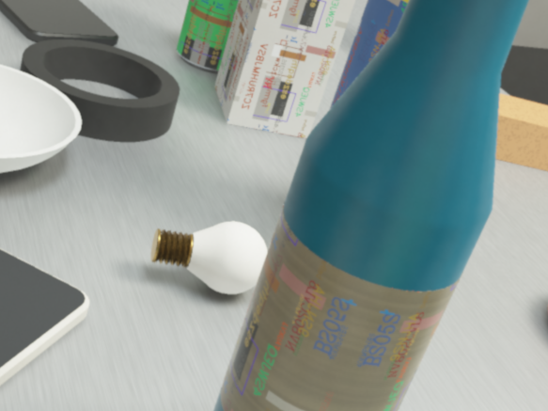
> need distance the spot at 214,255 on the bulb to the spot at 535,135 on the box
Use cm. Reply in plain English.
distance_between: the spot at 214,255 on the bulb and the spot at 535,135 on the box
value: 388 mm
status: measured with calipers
It comes to 38.8 centimeters.
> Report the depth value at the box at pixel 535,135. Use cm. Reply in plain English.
That's 69.6 centimeters.
